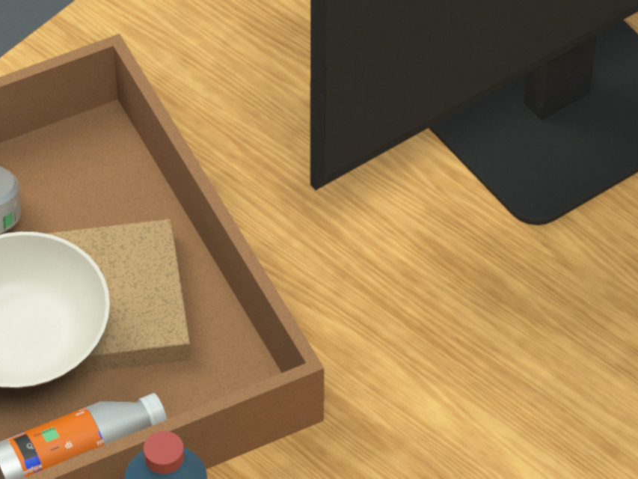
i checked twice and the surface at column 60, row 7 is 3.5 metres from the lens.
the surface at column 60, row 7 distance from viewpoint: 3.5 metres.
